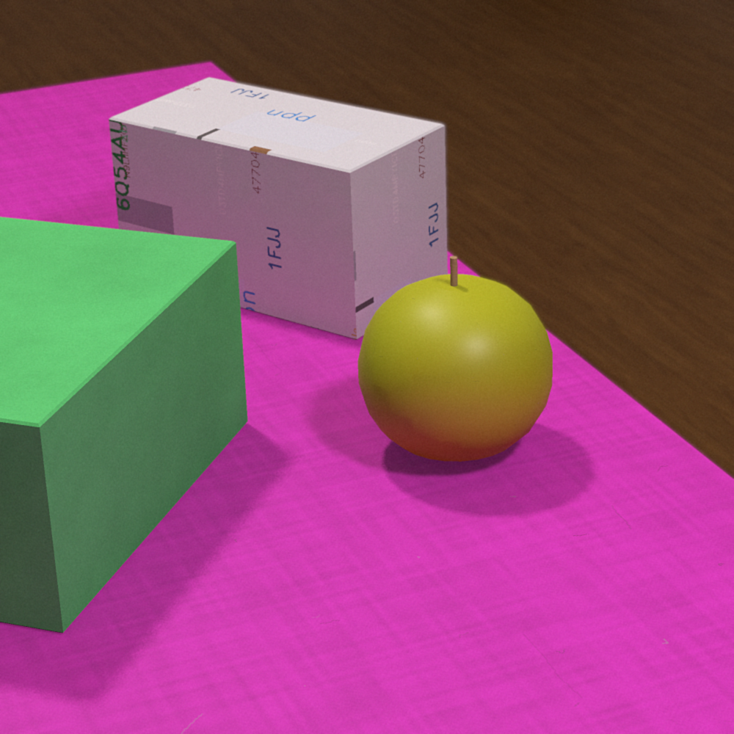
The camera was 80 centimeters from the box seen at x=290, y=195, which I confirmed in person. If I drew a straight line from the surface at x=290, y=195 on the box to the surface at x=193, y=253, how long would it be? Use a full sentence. A straight line from the surface at x=290, y=195 on the box to the surface at x=193, y=253 would be 10.3 centimeters long.
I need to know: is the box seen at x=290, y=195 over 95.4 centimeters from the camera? no
